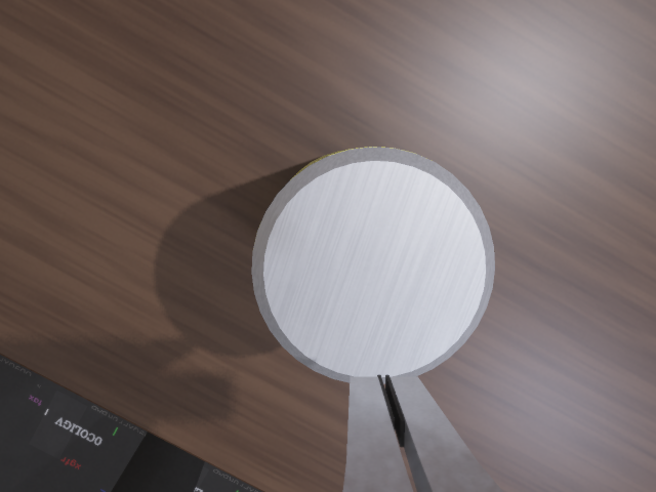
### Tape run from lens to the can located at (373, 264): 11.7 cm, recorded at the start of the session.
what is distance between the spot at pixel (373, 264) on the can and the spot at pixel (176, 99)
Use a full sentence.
Taking depth into account, the spot at pixel (373, 264) on the can and the spot at pixel (176, 99) are 10.9 cm apart.

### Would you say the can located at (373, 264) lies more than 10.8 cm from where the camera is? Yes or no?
yes

